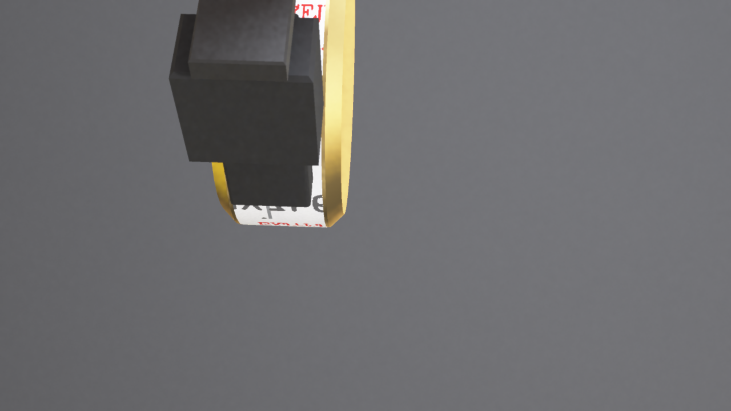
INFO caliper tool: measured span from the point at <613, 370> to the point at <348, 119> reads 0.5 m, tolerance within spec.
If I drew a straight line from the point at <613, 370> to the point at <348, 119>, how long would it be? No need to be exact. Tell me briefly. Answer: It comes to 0.5 m.
